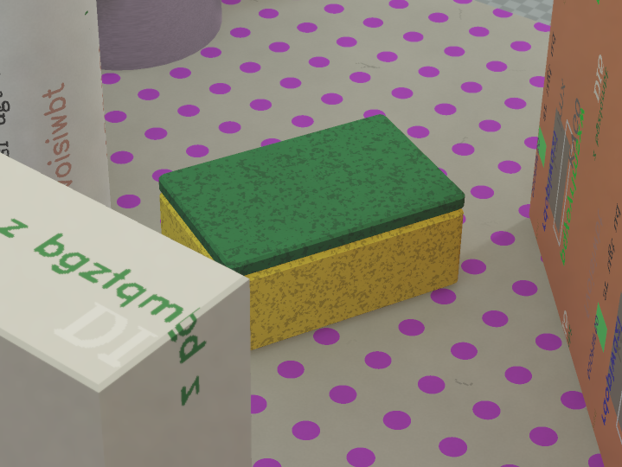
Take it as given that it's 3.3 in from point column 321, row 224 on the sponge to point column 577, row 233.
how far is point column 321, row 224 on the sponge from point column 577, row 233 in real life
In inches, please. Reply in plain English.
A string stretched from point column 321, row 224 on the sponge to point column 577, row 233 would measure 3.3 in.
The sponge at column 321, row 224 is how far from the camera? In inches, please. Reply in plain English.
In camera coordinates, the sponge at column 321, row 224 has a depth of 21.8 in.
